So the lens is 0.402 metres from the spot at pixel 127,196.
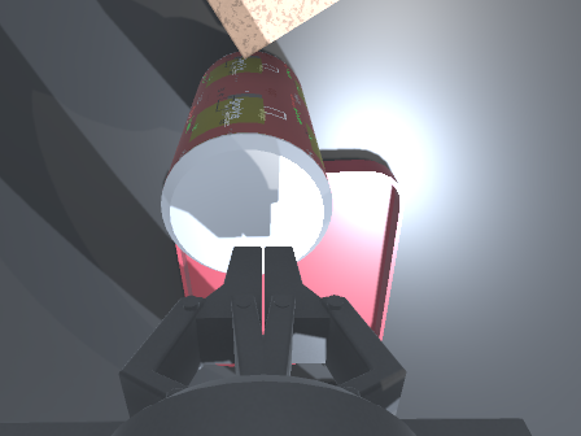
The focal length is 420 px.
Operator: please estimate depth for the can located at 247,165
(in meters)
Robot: 0.202
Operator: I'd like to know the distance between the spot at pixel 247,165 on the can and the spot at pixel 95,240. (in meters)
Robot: 0.295
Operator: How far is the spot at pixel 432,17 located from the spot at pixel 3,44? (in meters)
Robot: 0.338
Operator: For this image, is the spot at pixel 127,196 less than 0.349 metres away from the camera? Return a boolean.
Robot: false
